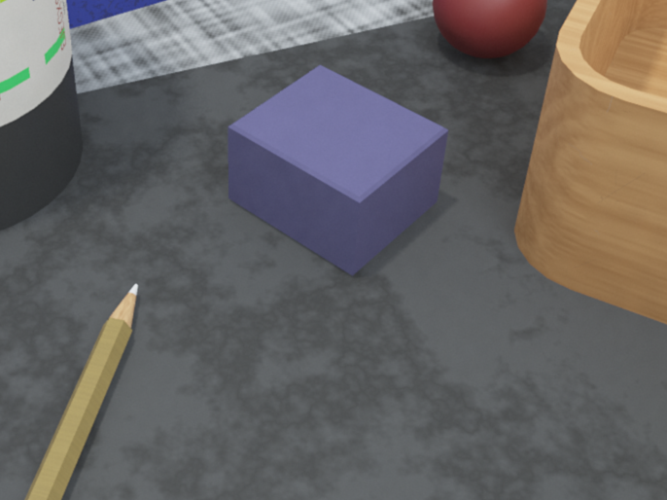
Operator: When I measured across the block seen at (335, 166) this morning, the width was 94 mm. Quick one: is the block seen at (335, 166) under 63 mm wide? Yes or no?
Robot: No.
